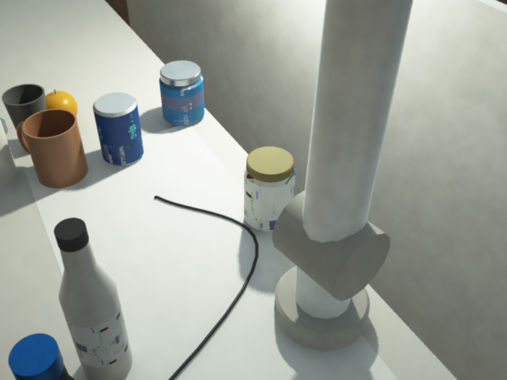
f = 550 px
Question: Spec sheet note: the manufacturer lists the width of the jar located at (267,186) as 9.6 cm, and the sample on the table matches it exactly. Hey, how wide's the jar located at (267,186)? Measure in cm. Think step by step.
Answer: True size = 9.6 cm (from the question)
There's nothing to calculate: the width is 9.6 cm.
